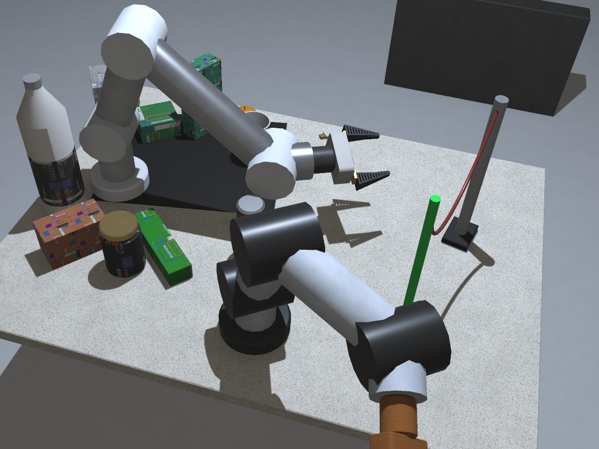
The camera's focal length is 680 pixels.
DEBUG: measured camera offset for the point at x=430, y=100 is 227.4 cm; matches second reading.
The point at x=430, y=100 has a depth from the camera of 227.4 cm.
